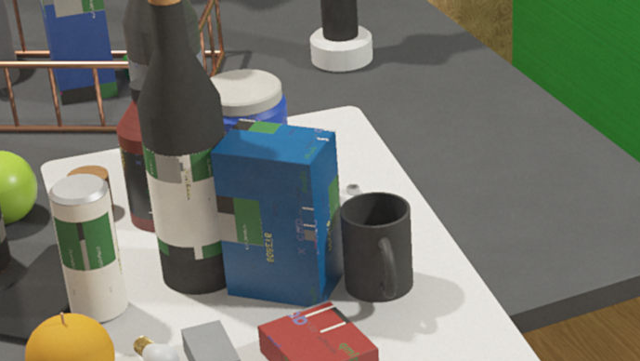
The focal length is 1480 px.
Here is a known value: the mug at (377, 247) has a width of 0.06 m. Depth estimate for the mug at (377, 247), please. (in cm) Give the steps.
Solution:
Real size ≈ 6.0 cm, as given
Edges: (343, 248), (412, 246)
Apparent size = √((412 − 343)² + (248 − 246)²) = 69 px
Depth = focal length × real size ÷ apparent size = 1480 × 6.0 ÷ 69 = 128.7 cm
